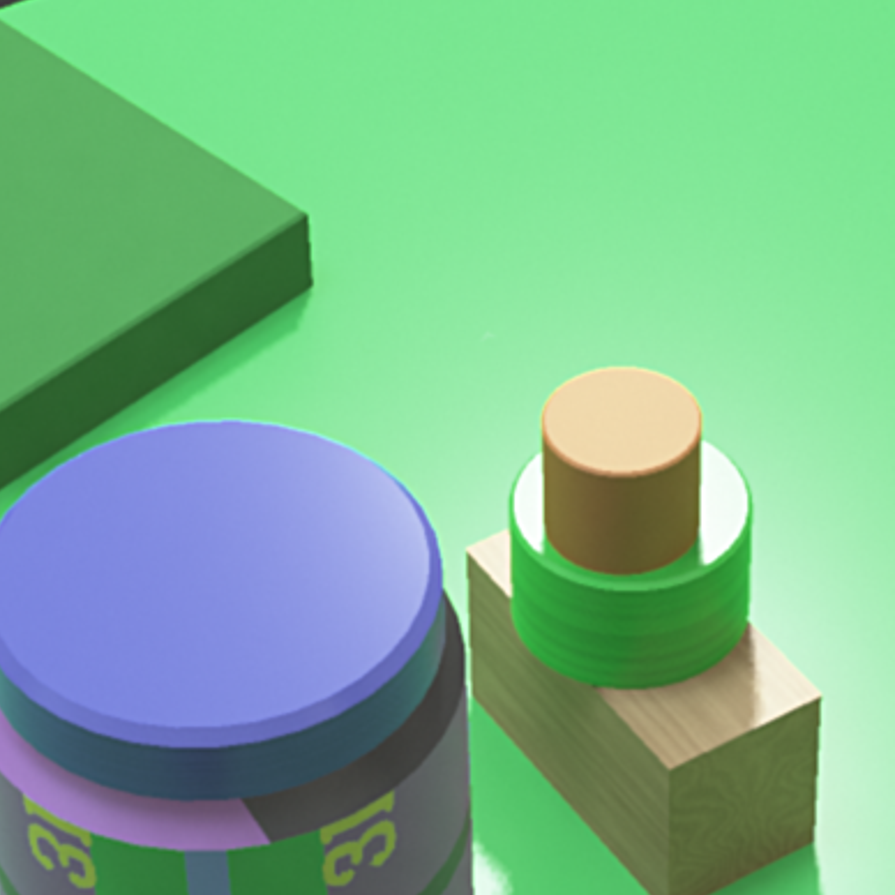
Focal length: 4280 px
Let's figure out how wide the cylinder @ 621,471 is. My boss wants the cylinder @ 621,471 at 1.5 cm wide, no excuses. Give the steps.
Depth ~ 72.3 cm
Opposite edges: (543, 470), (700, 470)
Apparent size = 700 - 543 = 157 px
Physical size = depth * apparent size / focal length = 72.3 * 157 / 4280 = 2.7 cm
